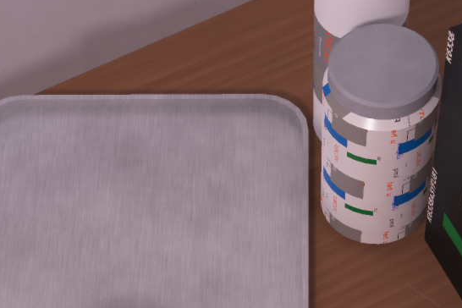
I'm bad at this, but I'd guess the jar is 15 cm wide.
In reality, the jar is 7 cm wide.
